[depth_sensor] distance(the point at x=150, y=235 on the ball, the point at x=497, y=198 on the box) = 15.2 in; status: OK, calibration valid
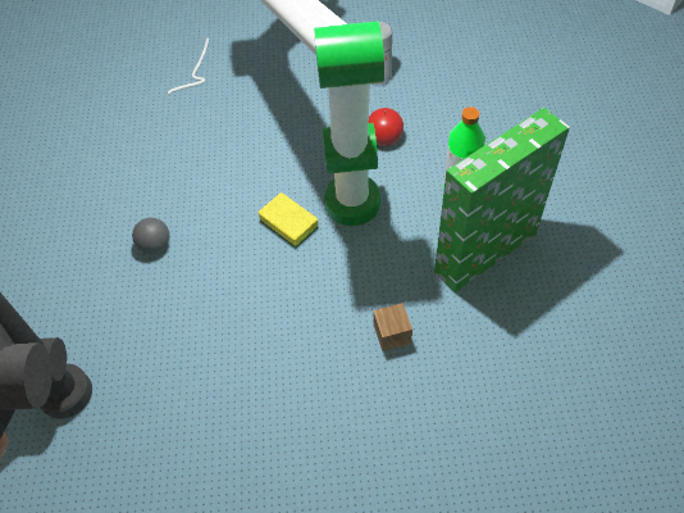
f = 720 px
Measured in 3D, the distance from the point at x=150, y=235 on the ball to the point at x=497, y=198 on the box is 15.2 in.
